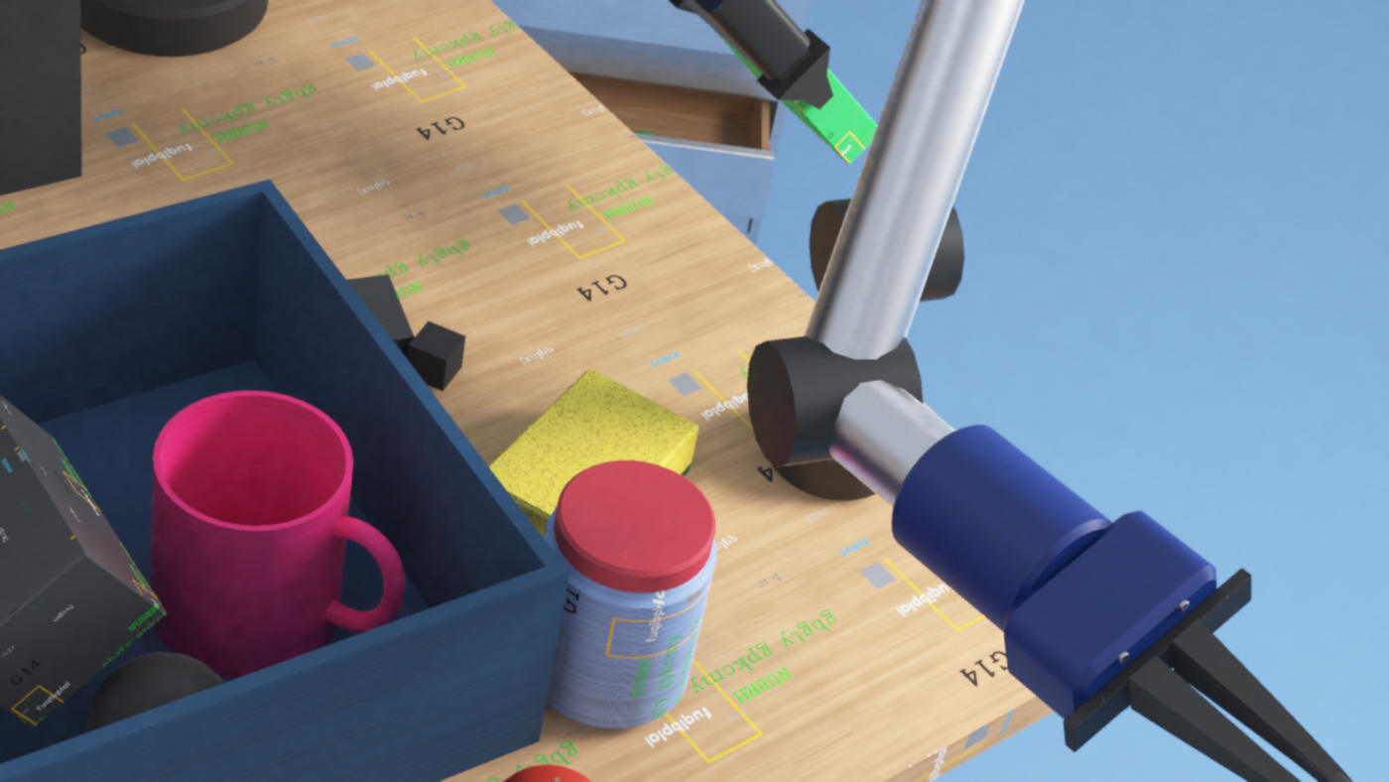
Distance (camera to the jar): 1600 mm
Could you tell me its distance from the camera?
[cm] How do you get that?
Distance from the camera ≈ 160.0 cm (as stated)
So the depth is 160.0 cm.
